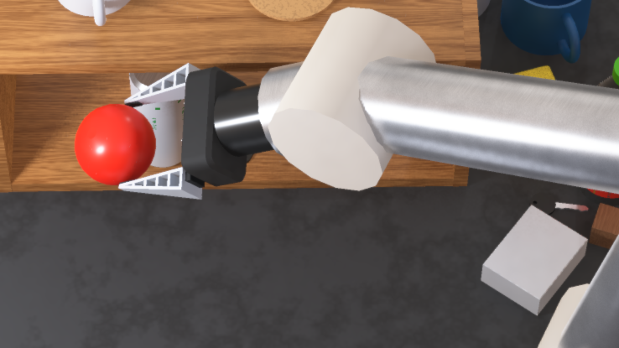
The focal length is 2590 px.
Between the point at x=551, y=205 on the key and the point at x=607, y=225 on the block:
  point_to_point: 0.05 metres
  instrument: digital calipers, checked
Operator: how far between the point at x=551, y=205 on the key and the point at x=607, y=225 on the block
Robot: 0.05 metres
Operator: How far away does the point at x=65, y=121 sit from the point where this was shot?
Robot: 1.87 metres
